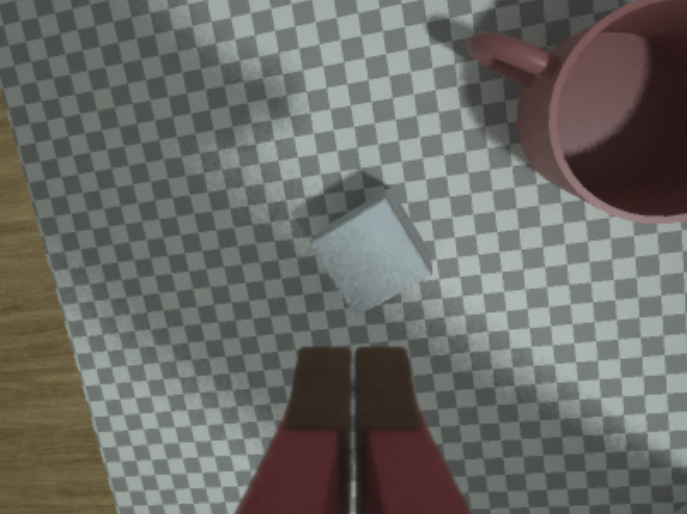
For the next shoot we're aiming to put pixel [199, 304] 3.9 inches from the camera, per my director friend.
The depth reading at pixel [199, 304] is 13.6 inches.
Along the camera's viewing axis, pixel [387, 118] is 11.8 inches out.
